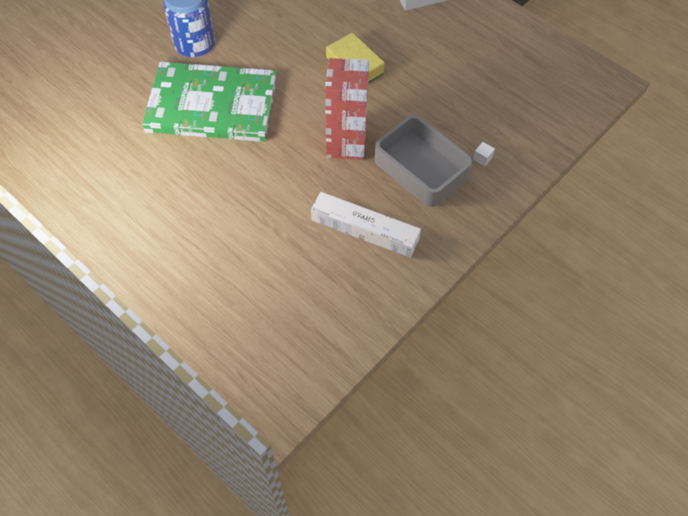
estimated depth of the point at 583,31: 2.53 metres
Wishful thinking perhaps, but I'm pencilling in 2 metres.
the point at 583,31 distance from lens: 2.53 metres
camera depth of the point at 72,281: 1.26 metres
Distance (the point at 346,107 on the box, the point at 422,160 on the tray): 0.21 metres
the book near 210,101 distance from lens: 1.54 metres
